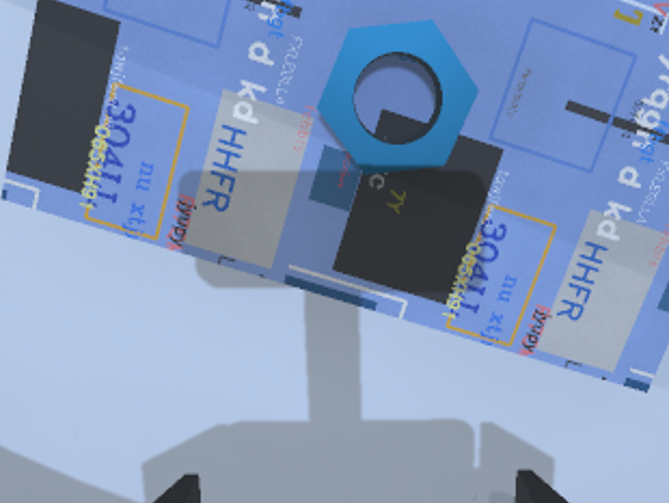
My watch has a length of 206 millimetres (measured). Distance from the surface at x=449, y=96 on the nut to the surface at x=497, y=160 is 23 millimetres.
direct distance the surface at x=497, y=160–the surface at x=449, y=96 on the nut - 23 millimetres
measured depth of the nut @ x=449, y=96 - 142 millimetres
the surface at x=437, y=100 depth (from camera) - 153 millimetres
